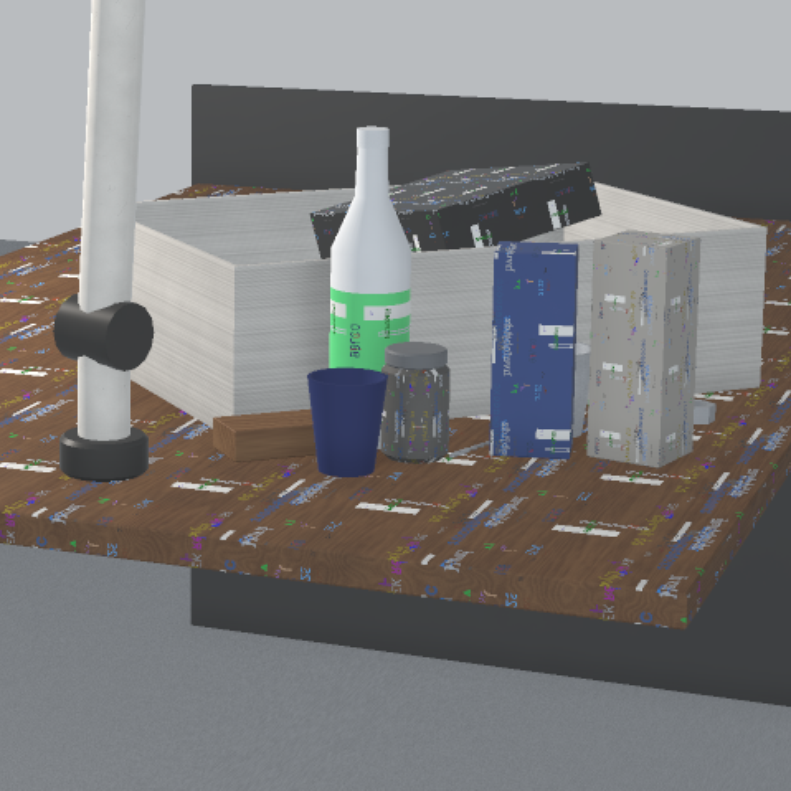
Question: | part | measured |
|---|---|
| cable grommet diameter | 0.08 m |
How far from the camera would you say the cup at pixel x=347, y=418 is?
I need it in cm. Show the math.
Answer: True span ≈ 6.1 cm
Opposite edges: (312, 422), (380, 422)
Span in pixels = 380 − 312 = 68 px
Focal length ≈ 2500 px
Distance = focal length × true span ÷ span in pixels = 2500 × 6.1 ÷ 68 = 224.3 cm
